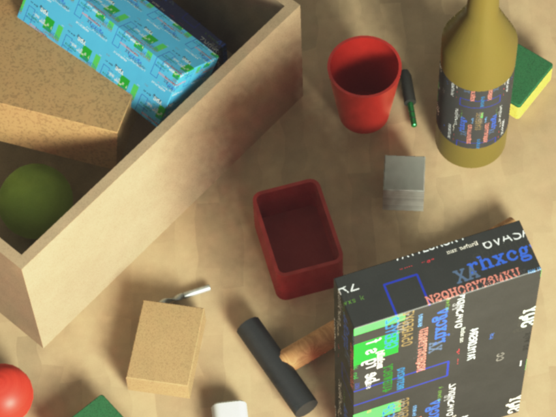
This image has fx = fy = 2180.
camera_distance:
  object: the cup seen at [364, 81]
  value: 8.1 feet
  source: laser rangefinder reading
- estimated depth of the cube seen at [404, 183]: 7.8 feet
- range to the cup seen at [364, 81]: 8.1 feet
